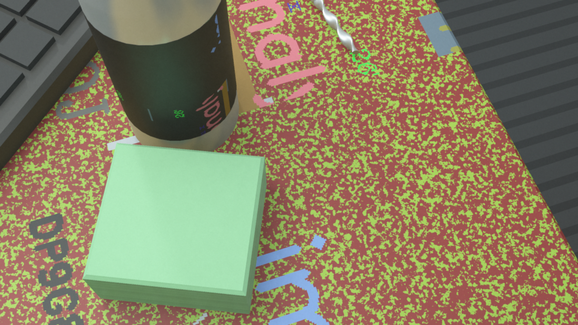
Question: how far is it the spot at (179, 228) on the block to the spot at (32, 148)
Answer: approx. 8 centimeters

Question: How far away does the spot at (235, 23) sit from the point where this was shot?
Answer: approx. 28.4 centimeters

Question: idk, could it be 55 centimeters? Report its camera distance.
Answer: approx. 28.4 centimeters

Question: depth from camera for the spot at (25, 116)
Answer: approx. 25 centimeters

